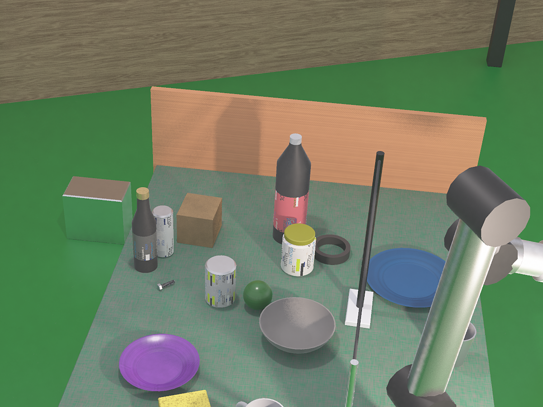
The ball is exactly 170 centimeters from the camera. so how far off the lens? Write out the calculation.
Distance from the camera ≈ 170.0 cm (from the question)
So the depth is 170.0 cm.
